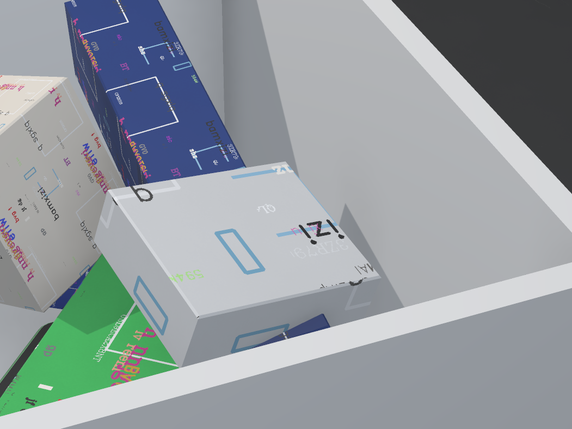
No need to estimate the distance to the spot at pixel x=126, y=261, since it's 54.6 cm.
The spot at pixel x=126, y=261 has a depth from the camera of 54.6 cm.
